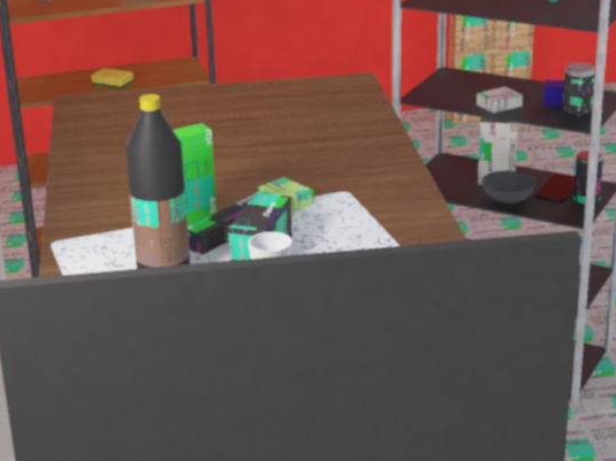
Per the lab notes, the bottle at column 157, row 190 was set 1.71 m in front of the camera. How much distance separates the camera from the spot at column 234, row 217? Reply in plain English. The camera is separated from the spot at column 234, row 217 by 1.89 m.
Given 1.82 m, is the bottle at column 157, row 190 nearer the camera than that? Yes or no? yes
